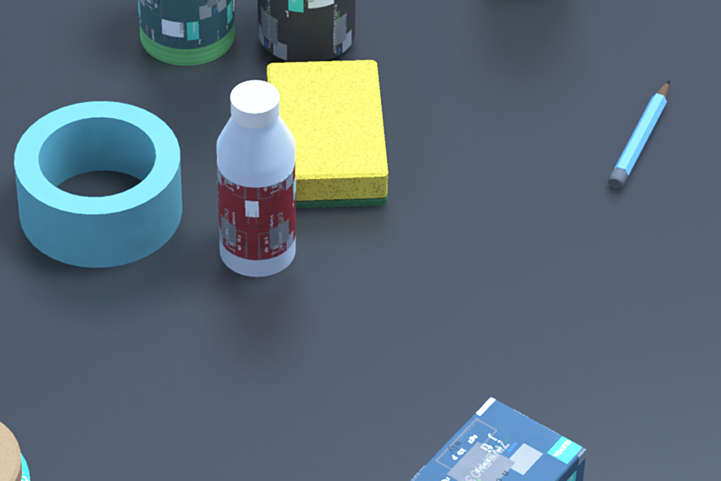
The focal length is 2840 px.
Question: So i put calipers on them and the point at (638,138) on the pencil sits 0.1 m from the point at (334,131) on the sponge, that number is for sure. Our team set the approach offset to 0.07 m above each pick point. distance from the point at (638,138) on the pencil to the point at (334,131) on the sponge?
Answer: It comes to 0.1 m.

